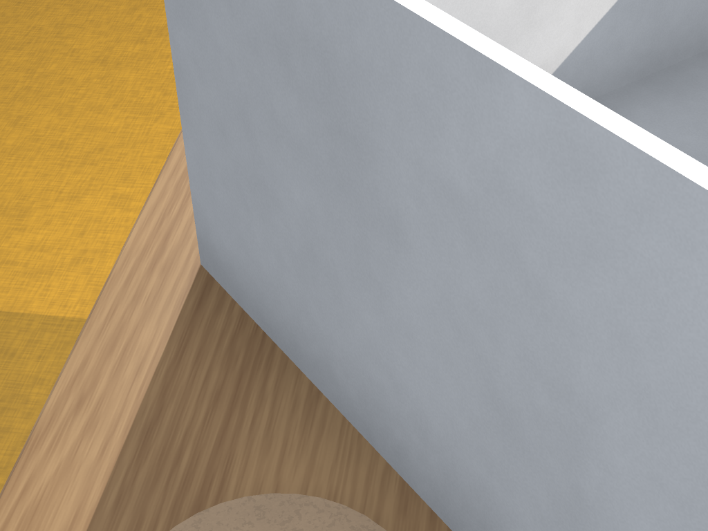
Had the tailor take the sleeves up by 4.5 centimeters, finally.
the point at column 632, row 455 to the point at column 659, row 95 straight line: 33 centimeters
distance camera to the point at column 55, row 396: 40 centimeters
